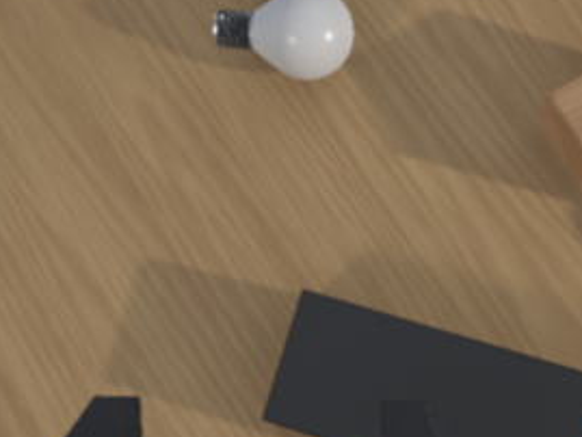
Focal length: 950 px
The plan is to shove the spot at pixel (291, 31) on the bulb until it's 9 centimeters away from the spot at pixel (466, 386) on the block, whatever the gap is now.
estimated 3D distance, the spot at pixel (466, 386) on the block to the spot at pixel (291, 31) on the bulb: 16 centimeters.
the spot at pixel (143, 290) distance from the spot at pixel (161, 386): 4 centimeters.
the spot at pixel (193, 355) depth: 41 centimeters.
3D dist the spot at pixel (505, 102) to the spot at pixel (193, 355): 17 centimeters.
